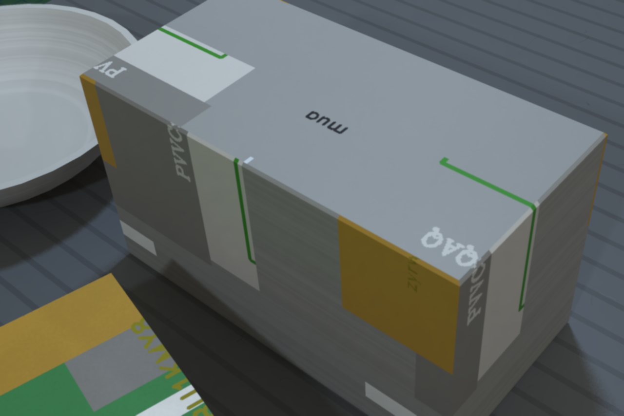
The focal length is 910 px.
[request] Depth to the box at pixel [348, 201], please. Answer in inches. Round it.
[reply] 8 in from the camera.
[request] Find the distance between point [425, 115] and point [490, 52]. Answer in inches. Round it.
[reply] About 6 in apart.
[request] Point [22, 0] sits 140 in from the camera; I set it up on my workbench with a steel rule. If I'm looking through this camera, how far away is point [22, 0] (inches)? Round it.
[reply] The depth is 140 in.
